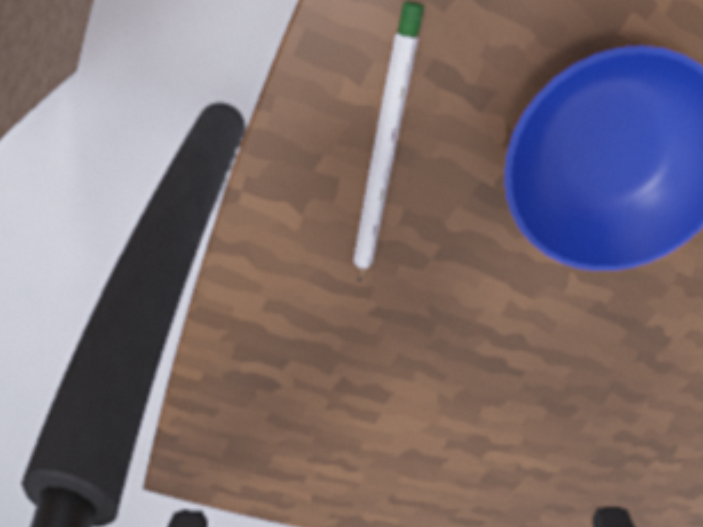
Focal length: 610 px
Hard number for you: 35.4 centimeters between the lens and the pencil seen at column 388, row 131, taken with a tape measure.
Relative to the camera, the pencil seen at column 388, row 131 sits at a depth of 35.4 centimeters.
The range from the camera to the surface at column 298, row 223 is 40.7 centimeters.
